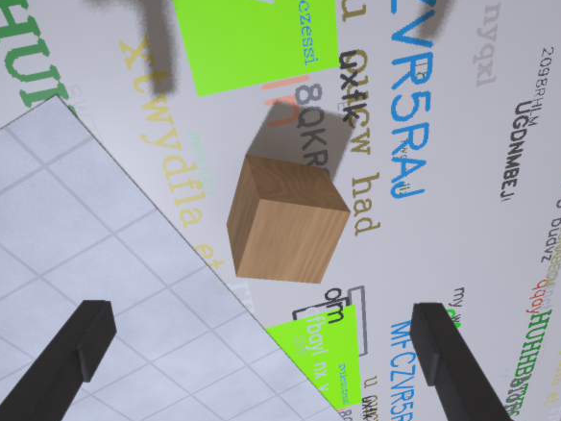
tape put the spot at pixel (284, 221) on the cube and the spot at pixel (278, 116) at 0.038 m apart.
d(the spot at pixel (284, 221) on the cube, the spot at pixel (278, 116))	0.038 m
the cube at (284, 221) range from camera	0.135 m
